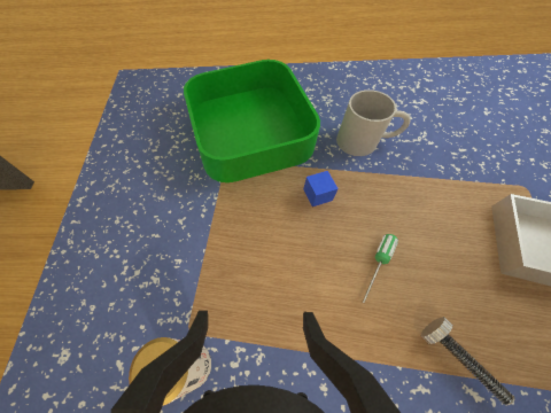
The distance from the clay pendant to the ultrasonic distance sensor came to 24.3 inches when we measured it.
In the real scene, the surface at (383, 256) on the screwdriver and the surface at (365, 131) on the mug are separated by 8.2 inches, point to point.
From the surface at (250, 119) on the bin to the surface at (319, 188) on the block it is 9 inches.
